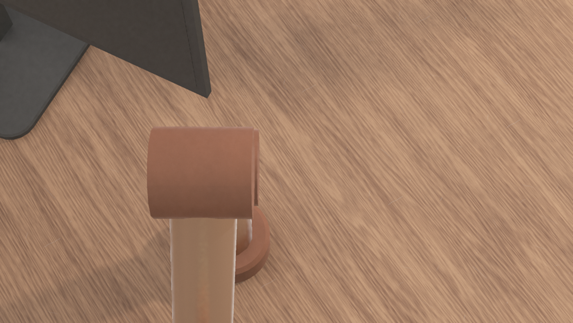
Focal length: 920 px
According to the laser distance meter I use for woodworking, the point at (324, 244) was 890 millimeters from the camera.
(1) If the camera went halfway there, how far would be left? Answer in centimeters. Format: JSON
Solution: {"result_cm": 44.5}
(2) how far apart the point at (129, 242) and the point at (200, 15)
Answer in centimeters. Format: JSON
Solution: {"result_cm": 26.4}
